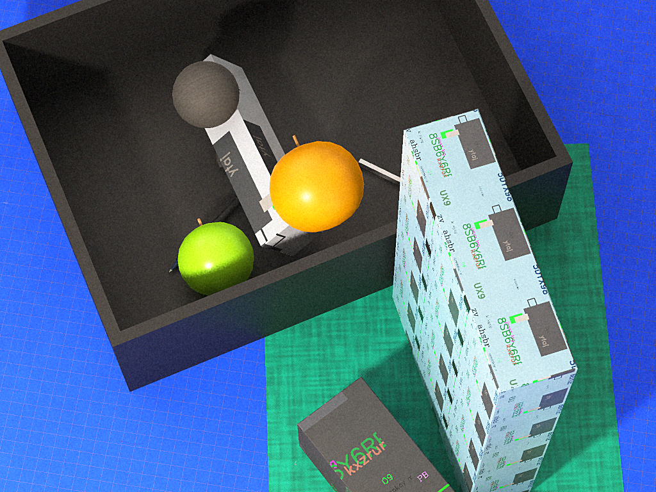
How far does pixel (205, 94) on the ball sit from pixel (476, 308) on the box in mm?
It comes to 406 millimetres.

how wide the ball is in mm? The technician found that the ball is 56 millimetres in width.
I'll go with the given 56 millimetres.

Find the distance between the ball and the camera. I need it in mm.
Depth: 1513 millimetres.

